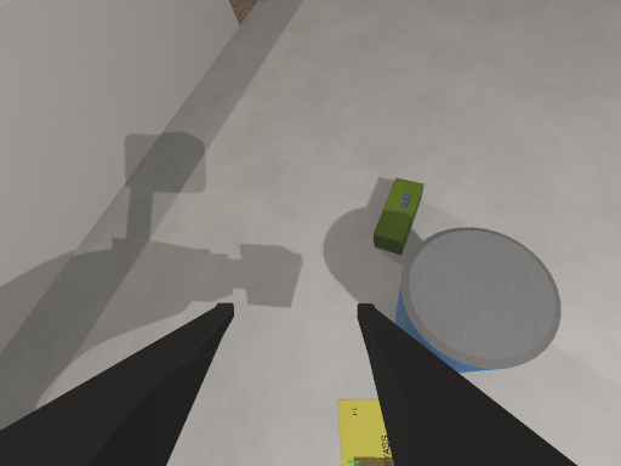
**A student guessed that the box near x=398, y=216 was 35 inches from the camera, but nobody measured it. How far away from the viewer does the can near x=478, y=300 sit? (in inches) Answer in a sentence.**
The camera is separated from the can near x=478, y=300 by 6 inches.

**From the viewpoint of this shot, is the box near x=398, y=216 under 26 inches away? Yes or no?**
Yes.

